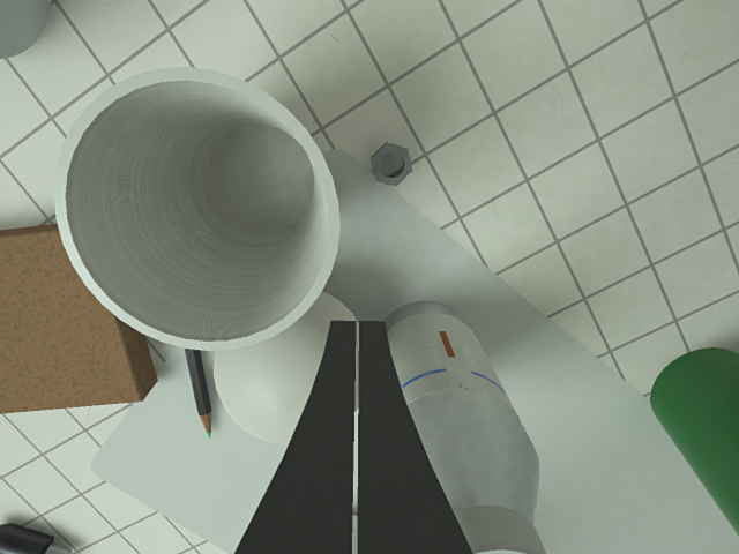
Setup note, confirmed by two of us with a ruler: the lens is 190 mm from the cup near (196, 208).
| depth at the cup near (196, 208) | 190 mm. |
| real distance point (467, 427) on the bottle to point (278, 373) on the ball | 68 mm. |
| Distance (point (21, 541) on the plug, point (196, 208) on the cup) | 234 mm. |
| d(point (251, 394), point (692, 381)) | 199 mm. |
